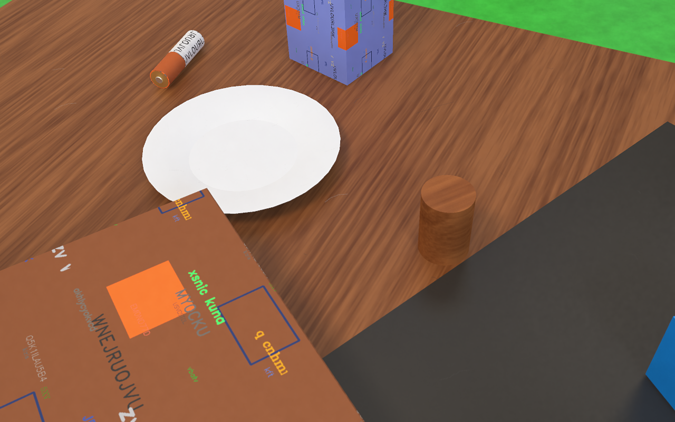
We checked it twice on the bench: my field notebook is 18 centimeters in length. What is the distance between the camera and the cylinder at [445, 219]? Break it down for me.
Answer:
True size ≈ 3.2 cm
Endpoints: (419, 218), (472, 221)
Apparent size = √((472 - 419)² + (221 - 218)²) = 53 px
Focal length ≈ 730 px
Depth = focal length × true size / apparent size = 730 × 3.2 / 53 = 44.1 cm
